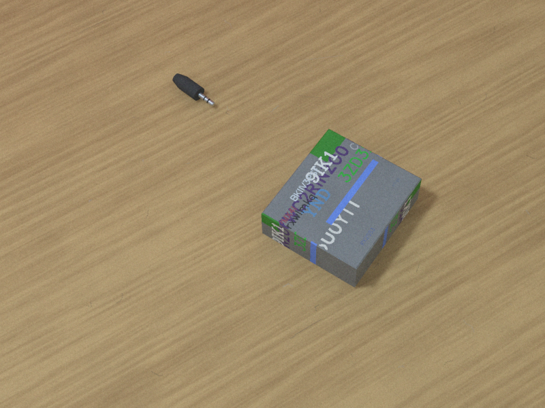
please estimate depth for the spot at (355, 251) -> It's roughly 629 millimeters from the lens.
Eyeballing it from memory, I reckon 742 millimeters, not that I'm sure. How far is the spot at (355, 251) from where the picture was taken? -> Somewhere near 629 millimeters.
